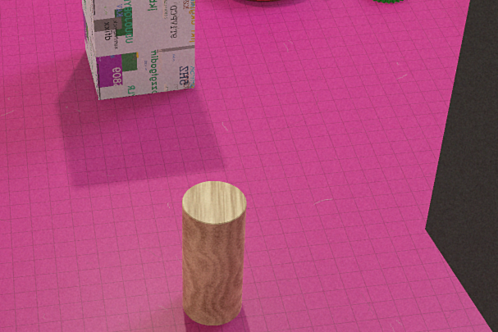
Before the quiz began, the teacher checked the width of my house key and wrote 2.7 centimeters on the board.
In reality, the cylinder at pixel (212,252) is 3.3 centimeters wide.
